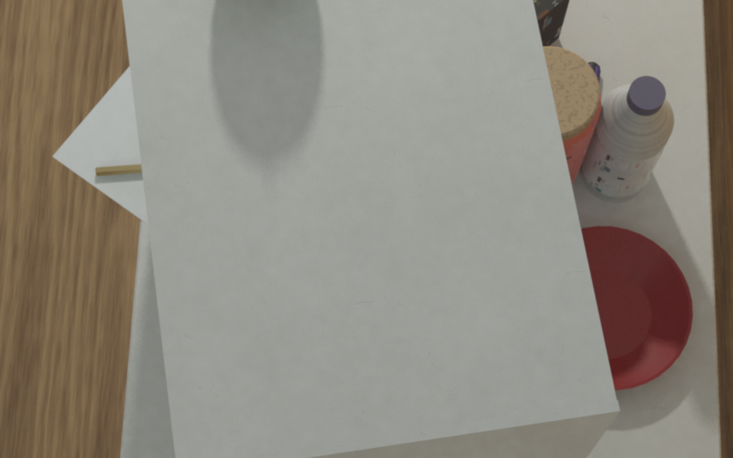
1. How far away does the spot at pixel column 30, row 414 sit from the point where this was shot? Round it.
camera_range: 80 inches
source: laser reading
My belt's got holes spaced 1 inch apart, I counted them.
80 inches
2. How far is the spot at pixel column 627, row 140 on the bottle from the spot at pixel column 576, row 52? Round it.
about 8 inches
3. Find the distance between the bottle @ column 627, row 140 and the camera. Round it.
about 53 inches
